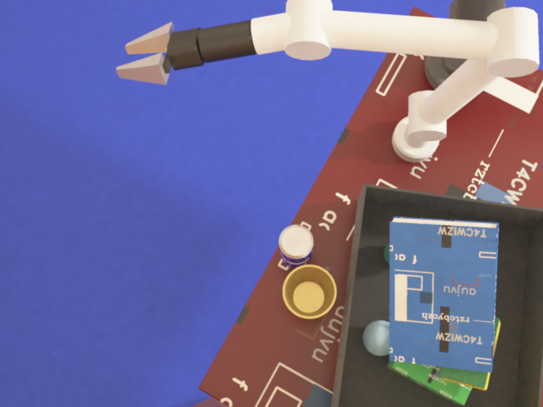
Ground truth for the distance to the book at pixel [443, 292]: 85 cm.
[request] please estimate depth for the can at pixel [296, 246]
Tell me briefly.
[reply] Depth: 90 cm.
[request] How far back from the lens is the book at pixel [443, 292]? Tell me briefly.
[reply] The stated value is 85 cm.
